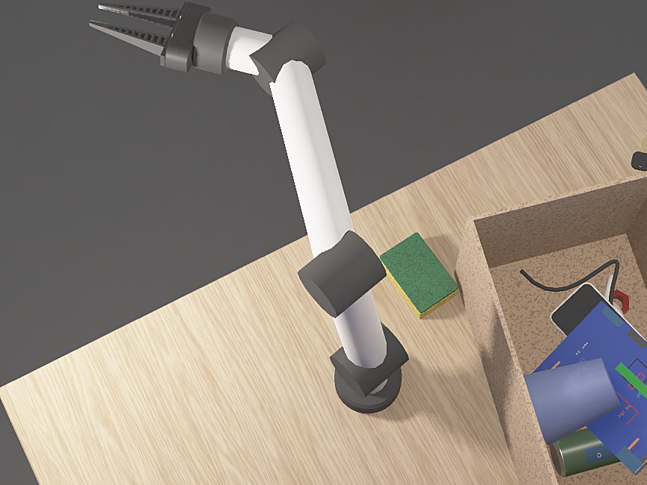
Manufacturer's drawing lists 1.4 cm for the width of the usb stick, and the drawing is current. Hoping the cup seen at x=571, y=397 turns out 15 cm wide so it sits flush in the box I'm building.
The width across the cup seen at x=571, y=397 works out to 10 cm.
